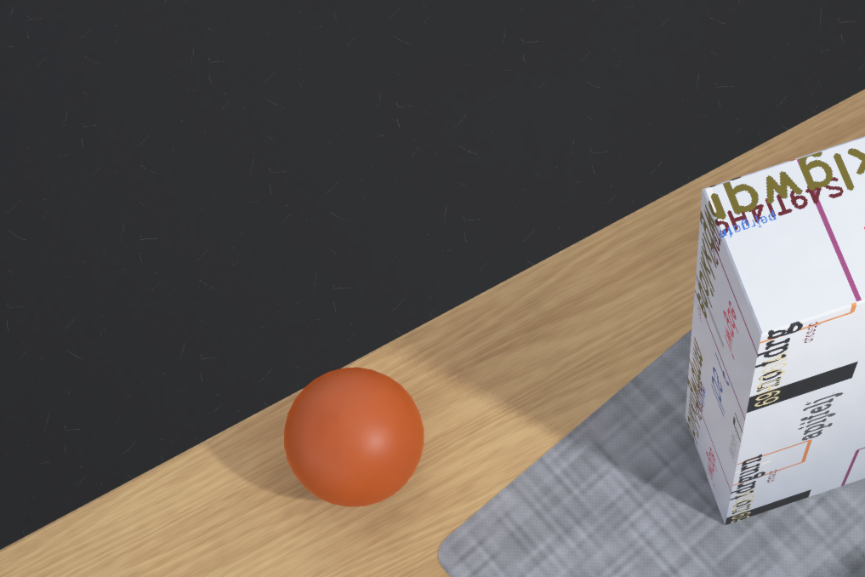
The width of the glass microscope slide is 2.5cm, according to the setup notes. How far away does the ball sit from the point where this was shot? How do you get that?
Real size: about 6.5 cm
Edge pixels: (284, 437), (423, 437)
Apparent size = 423 - 284 = 139 px
Focal length: about 1700 px
Depth = focal length * real size / apparent size = 1700 * 6.5 / 139 = 79.5 cm
